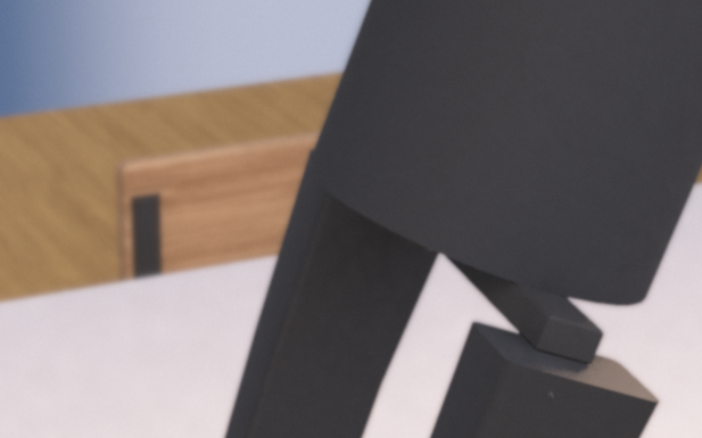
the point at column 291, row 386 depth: 0.41 metres
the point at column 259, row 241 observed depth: 2 metres
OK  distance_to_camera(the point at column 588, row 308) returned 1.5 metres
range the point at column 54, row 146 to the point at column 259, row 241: 2.64 metres
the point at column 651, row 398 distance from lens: 0.32 metres
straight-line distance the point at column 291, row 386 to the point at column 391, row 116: 0.08 metres
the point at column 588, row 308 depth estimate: 1.5 metres
